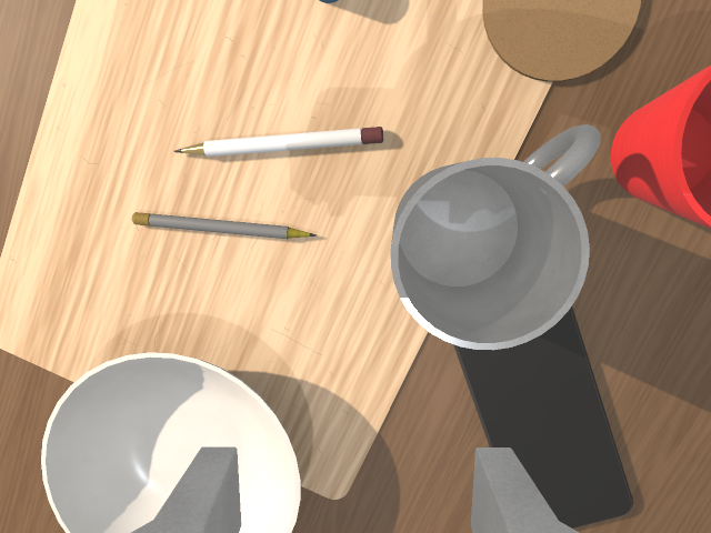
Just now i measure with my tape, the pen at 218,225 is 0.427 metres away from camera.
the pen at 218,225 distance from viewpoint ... 0.427 metres
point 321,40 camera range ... 0.403 metres
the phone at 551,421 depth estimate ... 0.434 metres
